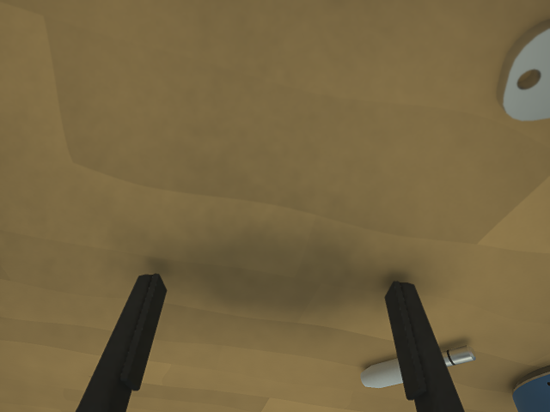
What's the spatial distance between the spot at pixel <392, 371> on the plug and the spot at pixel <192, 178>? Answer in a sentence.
Measured point to point, the spot at pixel <392, 371> on the plug and the spot at pixel <192, 178> are 13.6 centimetres apart.
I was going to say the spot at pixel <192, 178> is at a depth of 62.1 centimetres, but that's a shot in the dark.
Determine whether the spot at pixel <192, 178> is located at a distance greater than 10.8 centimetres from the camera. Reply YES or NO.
NO
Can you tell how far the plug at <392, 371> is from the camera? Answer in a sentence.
Relative to the camera, the plug at <392, 371> sits at a depth of 15.7 centimetres.
